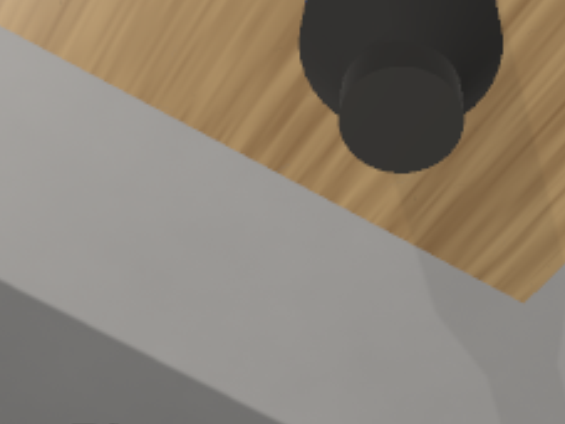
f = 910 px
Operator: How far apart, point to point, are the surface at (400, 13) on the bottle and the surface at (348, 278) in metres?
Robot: 0.206
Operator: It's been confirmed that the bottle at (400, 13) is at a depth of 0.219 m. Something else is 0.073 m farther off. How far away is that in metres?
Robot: 0.292
